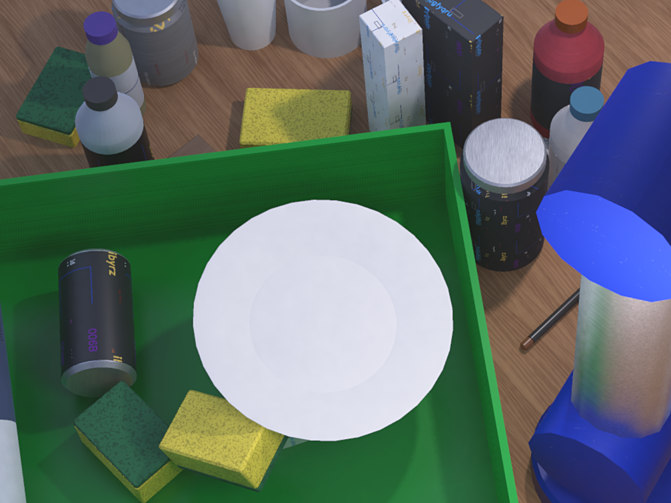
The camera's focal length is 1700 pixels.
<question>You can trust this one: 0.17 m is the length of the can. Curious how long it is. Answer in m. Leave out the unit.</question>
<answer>0.17</answer>
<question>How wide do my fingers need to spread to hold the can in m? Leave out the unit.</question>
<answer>0.08</answer>
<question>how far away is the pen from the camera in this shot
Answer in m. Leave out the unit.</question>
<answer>1.99</answer>
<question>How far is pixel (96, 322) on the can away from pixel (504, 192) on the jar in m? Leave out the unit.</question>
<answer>0.48</answer>
